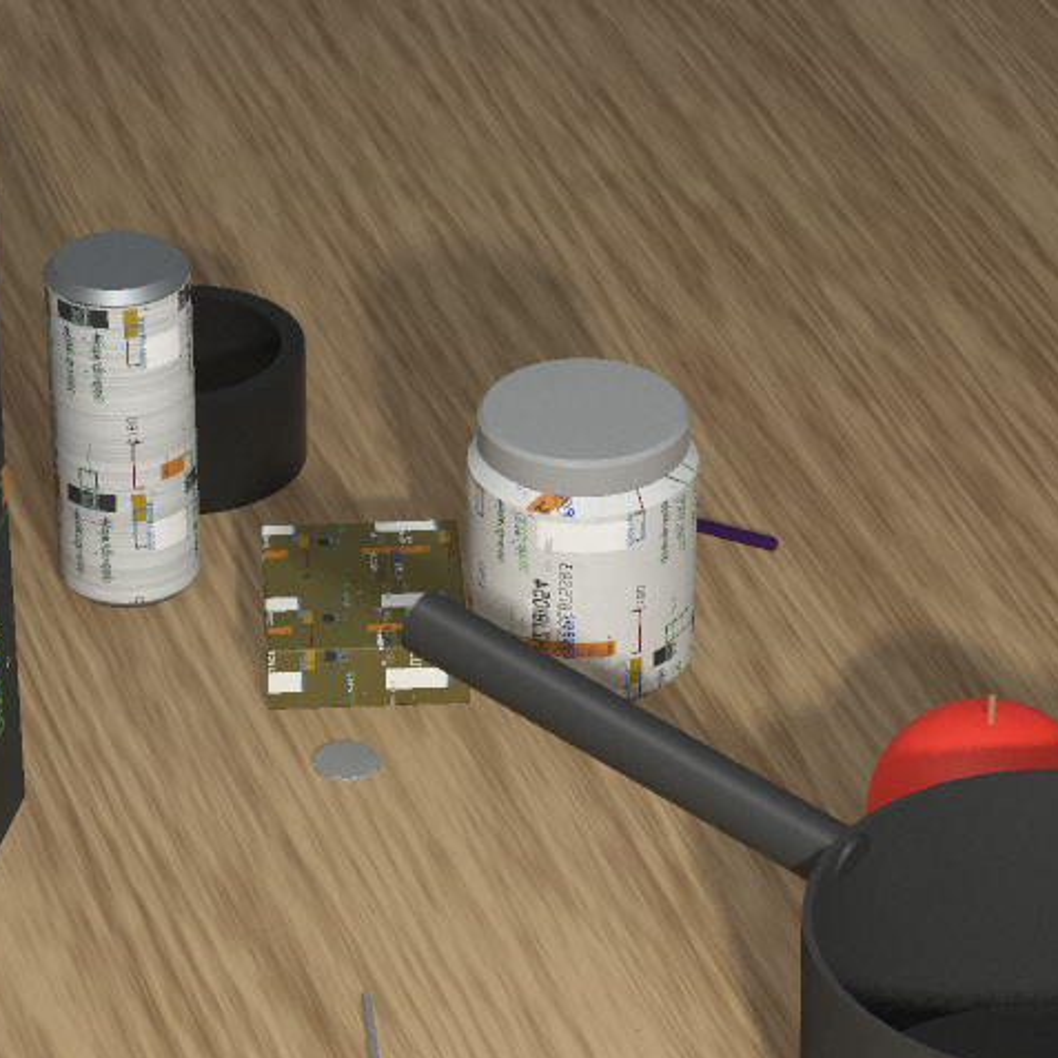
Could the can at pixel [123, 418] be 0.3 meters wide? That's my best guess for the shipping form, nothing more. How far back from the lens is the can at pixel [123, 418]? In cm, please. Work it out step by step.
Real size ≈ 5.2 cm
Edge pixels: (51, 421), (193, 416)
Size in pixels = √((193 - 51)² + (421 - 416)²) = 142 px
Focal length ≈ 5320 px
Distance = focal length · real size / size in pixels = 5320 · 5.2 / 142 = 194.8 cm
